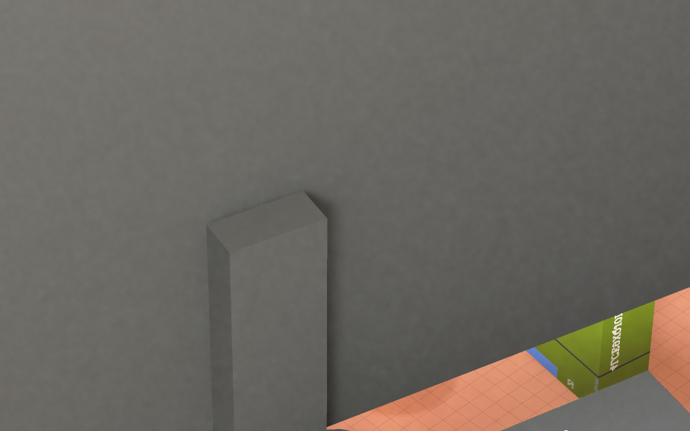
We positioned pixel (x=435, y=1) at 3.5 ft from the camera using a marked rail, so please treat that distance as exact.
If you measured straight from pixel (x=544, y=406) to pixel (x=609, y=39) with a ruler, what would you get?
~0.8 ft.

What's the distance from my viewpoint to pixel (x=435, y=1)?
3.5 ft.

